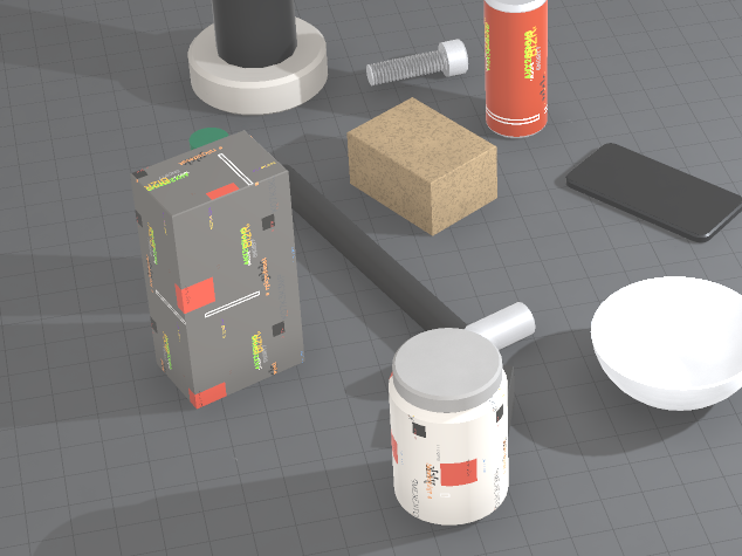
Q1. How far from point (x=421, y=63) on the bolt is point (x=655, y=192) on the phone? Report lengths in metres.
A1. 0.27 metres

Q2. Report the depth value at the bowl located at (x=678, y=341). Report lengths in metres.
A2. 1.68 metres

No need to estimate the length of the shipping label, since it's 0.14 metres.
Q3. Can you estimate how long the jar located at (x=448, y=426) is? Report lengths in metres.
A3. 0.14 metres

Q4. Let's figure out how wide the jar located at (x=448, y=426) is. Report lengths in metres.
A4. 0.08 metres

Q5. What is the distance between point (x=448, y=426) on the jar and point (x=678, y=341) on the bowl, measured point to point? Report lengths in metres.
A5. 0.27 metres

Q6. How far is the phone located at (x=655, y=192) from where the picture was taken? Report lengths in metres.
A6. 1.83 metres

